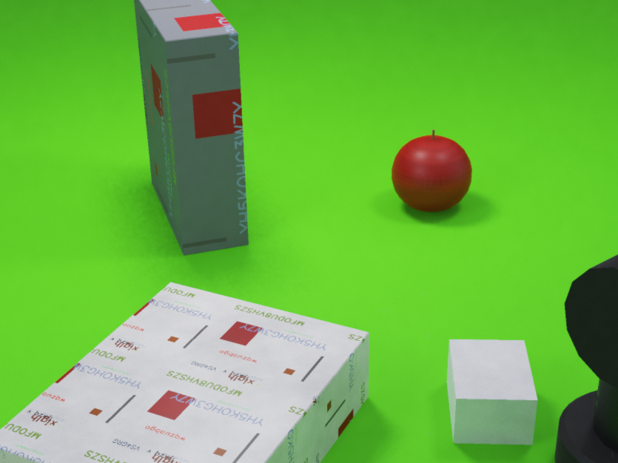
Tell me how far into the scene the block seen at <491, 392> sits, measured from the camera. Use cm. 75
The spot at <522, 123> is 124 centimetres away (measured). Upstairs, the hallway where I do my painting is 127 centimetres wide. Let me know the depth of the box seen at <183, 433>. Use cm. 66
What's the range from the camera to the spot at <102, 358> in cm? 74
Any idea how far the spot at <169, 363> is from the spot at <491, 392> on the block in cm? 22
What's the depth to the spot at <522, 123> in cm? 124
